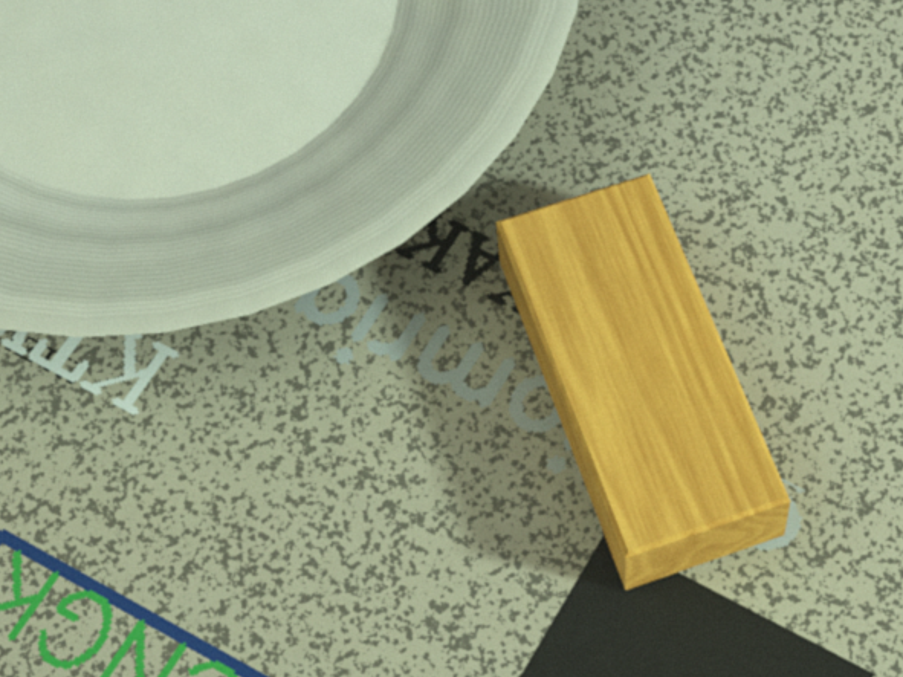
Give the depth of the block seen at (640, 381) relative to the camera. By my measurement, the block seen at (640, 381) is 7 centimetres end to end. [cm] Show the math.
True size ≈ 7.0 cm (as stated)
Edge pixels: (573, 197), (712, 558)
Apparent size = sqrt((712 - 573)^2 + (558 - 197)^2) = 387 px
Focal length ≈ 2110 px
Depth = focal length * true size / apparent size = 2110 * 7.0 / 387 = 38.2 cm
